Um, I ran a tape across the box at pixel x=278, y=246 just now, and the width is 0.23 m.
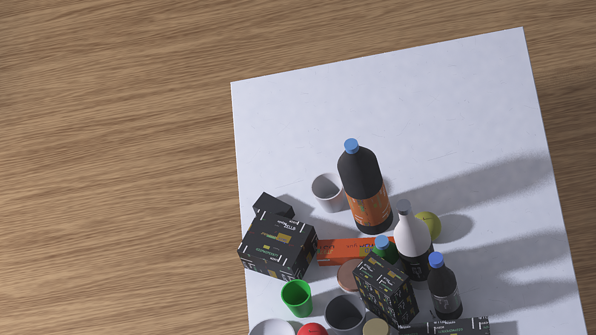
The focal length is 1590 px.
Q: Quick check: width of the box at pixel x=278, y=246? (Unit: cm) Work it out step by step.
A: Physical span: about 23.0 cm (your figure)
So the width is 23.0 cm.
